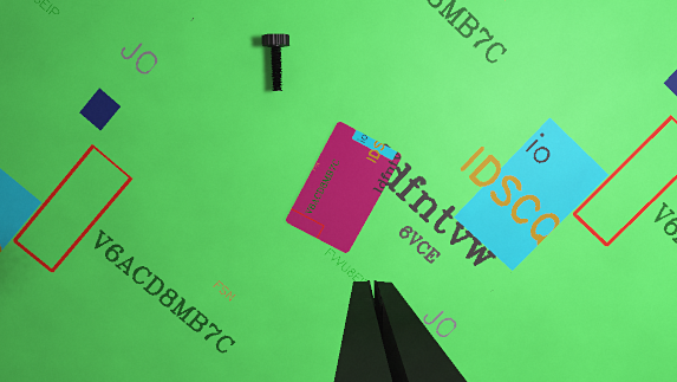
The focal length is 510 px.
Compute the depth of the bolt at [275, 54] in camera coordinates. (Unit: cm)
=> 34.9 cm.
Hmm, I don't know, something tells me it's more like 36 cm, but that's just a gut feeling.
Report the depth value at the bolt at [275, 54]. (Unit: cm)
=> 34.9 cm.
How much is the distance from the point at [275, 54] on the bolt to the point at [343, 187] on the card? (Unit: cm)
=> 10.6 cm.
